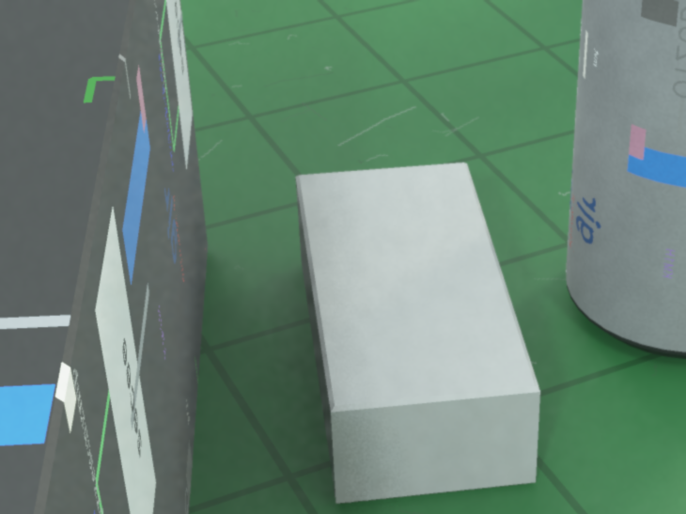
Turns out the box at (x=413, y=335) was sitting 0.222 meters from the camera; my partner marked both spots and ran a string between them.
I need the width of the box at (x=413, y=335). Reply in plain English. 0.03 meters wide.
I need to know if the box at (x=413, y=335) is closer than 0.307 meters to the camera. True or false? True.
